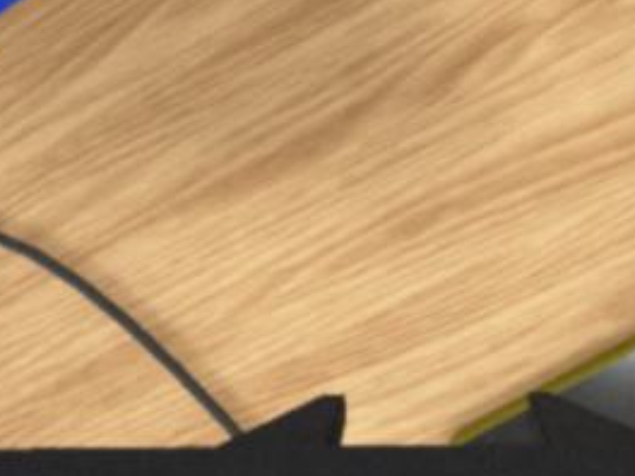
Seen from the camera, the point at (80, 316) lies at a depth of 224 millimetres.
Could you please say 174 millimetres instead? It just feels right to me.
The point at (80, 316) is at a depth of 224 millimetres.
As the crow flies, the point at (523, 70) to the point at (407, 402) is 122 millimetres.
